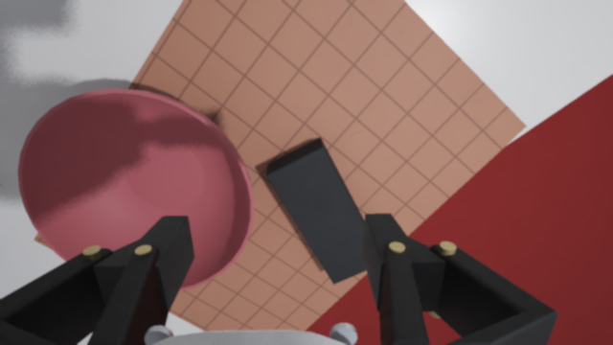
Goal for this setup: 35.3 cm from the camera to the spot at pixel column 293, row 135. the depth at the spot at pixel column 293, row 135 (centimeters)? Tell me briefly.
About 33.7 cm.

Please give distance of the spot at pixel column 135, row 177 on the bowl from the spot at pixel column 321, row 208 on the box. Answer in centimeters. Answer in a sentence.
My estimate is 18.7 cm.

